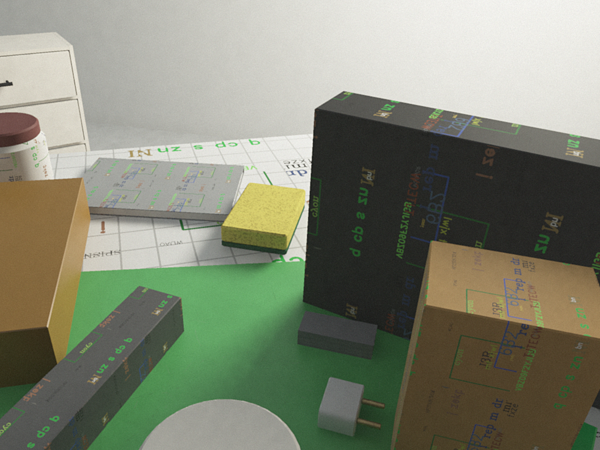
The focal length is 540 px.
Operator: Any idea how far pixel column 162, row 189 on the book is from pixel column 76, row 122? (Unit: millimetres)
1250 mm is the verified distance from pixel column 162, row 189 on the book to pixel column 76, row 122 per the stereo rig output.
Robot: 1250 mm
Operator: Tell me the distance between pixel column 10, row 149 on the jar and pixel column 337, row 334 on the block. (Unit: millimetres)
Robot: Around 414 mm
